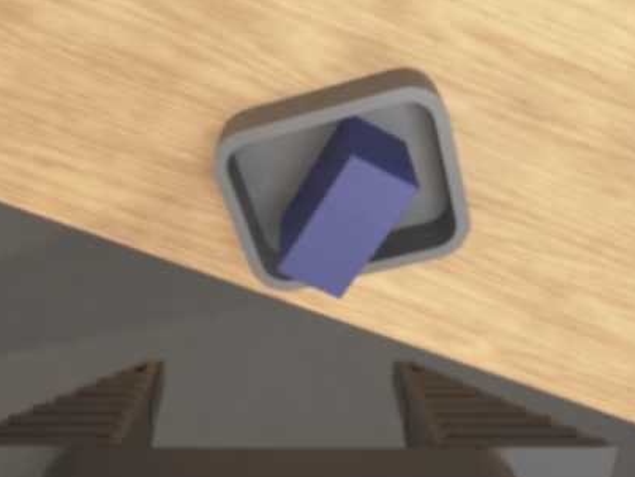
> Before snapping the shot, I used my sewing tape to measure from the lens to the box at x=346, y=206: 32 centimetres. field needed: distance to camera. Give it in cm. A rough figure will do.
32
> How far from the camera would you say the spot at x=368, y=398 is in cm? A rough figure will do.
47
